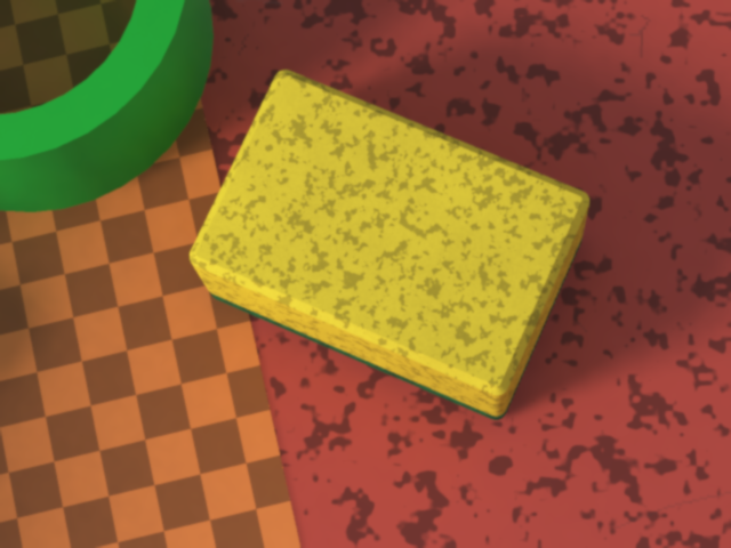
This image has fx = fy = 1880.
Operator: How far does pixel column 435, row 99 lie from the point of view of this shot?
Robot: Approx. 20.6 inches.
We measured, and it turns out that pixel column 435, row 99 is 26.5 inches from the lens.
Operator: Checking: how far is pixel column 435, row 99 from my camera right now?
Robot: 26.5 inches.
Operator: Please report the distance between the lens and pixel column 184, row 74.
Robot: Approx. 25.5 inches.
